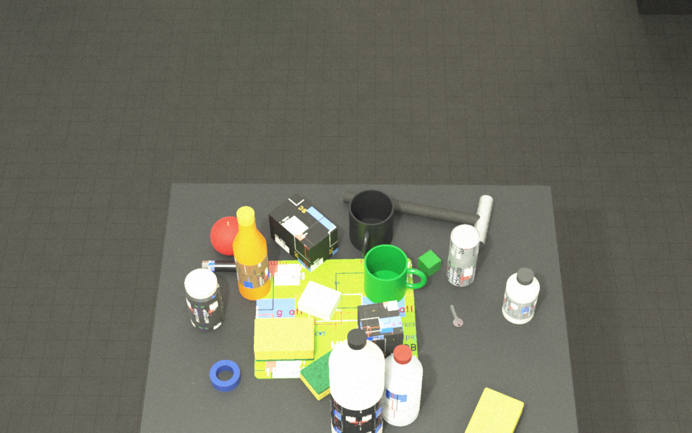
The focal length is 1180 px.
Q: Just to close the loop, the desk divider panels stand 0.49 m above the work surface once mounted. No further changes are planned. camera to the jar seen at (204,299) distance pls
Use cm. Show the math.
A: True span ~ 6.0 cm
Endpoints: (187, 303), (221, 296)
Span in the image = sqrt((221 - 187)**2 + (303 - 296)**2) = 35 px
Depth = focal length * true span / span in the image = 1180 * 6.0 / 35 = 202.3 cm
